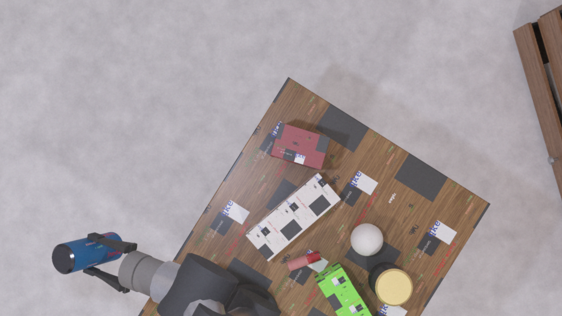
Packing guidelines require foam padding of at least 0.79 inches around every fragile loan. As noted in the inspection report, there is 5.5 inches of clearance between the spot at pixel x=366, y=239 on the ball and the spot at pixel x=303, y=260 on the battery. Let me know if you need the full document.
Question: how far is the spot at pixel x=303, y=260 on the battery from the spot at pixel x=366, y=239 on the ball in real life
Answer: 5.5 inches

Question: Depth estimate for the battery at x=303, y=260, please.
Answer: 60 inches

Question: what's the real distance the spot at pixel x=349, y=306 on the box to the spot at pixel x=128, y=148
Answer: 44.6 inches

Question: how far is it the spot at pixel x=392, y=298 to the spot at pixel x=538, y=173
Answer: 44.7 inches

